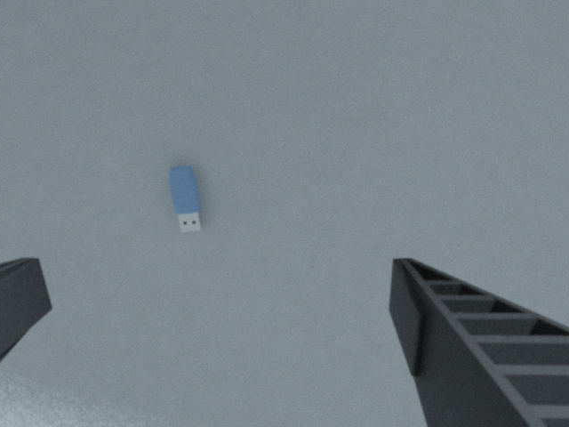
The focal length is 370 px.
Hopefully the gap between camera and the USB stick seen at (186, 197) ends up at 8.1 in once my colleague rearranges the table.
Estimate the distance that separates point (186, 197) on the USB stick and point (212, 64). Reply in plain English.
Estimated: 2.9 in.
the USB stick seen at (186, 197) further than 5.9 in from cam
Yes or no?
yes
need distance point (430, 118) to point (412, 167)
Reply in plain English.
Estimated: 1.1 in.
